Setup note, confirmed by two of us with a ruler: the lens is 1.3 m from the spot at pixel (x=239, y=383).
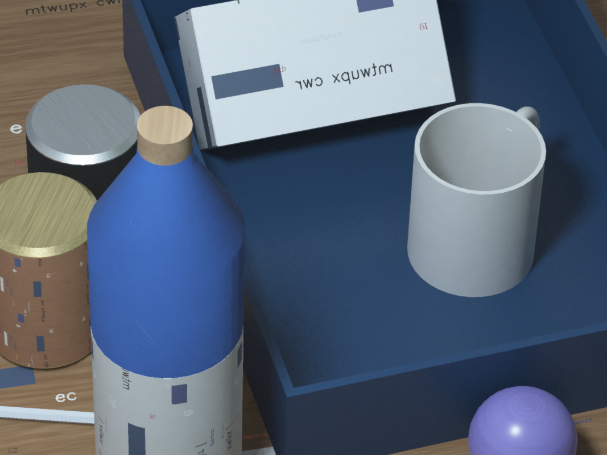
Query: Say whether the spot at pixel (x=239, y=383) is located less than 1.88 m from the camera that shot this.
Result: yes
